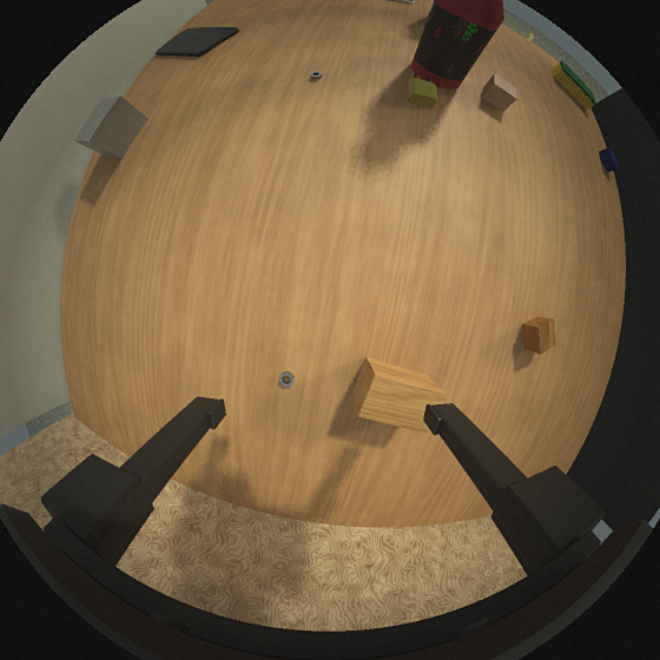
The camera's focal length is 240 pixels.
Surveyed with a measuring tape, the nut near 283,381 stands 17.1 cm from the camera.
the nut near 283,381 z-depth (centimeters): 17.1
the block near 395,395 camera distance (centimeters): 13.4
